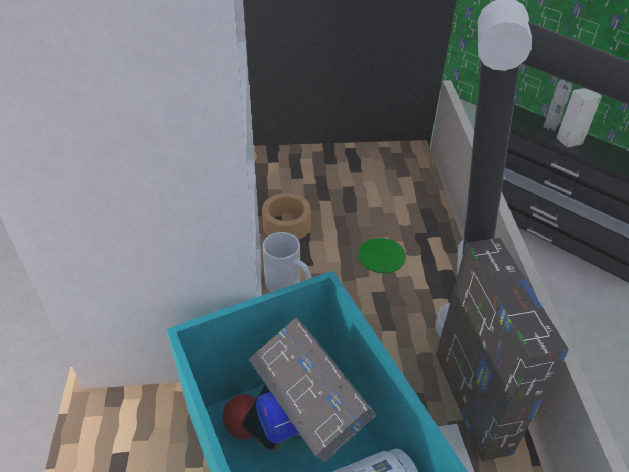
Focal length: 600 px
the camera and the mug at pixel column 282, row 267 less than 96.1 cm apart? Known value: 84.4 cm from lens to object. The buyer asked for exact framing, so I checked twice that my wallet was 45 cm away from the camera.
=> Yes.
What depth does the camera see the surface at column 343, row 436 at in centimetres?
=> Approximately 57.5 cm.
